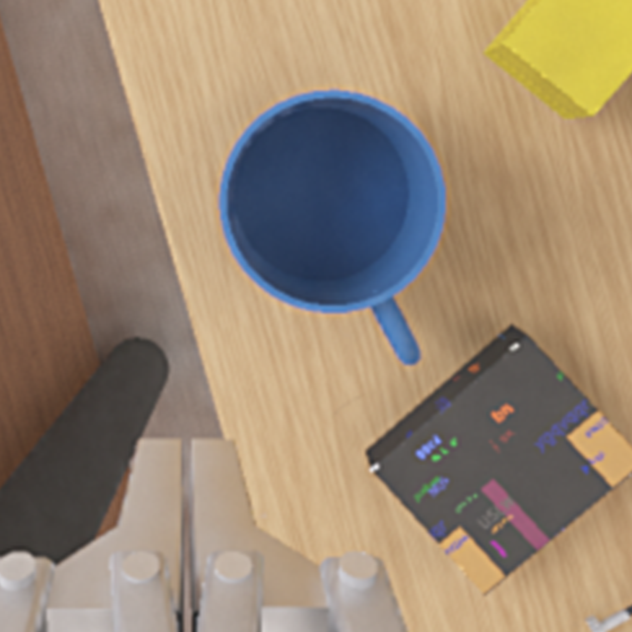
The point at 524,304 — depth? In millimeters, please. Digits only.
444
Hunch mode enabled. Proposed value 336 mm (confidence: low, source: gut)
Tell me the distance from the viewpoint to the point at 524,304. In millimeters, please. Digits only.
444
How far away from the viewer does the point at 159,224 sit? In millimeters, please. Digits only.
1206
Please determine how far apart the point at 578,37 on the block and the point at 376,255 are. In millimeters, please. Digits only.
132
